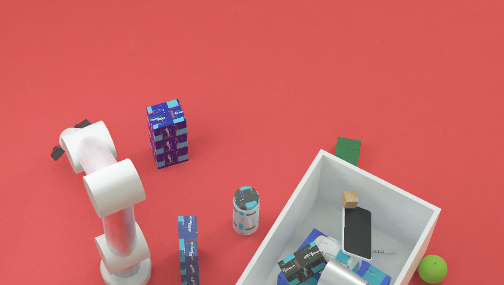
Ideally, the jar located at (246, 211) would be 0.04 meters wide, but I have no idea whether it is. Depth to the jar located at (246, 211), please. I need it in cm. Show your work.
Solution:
Actual size ≈ 6.0 cm
Edge pixels: (232, 210), (259, 211)
Apparent size = √((259 - 232)² + (211 - 210)²) = 27 px
Focal length ≈ 1130 px
Distance = focal length · actual size / apparent size = 1130 · 6.0 / 27 = 251.1 cm
